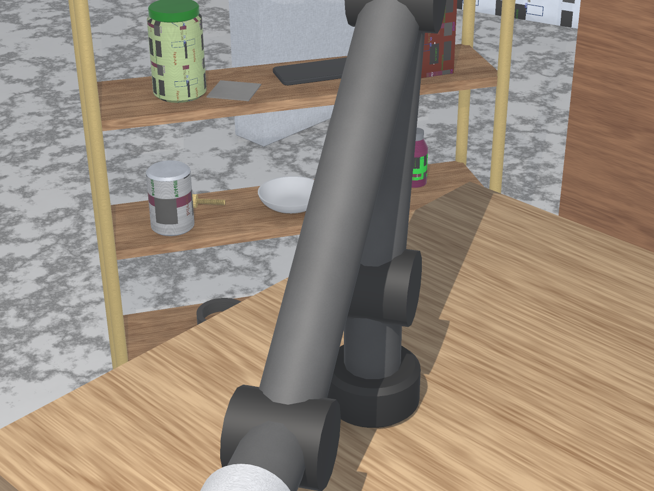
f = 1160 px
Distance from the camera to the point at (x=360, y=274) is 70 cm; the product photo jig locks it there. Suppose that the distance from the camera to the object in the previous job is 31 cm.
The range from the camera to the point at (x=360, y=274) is 70 cm.
